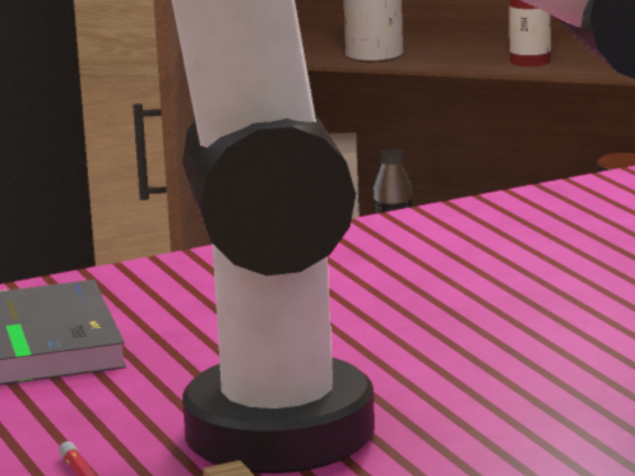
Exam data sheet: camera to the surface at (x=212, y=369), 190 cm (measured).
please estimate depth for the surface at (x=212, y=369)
190 cm

